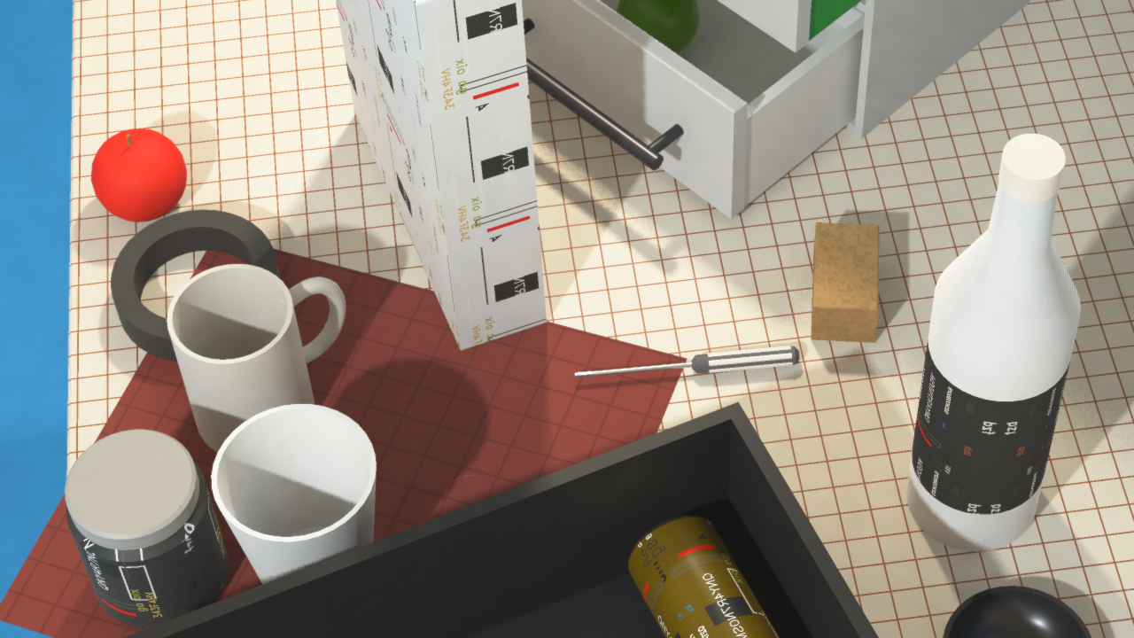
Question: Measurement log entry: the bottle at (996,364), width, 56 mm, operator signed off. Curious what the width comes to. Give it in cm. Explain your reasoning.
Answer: Real size ≈ 5.6 cm (your figure)
So the width is 5.6 cm.
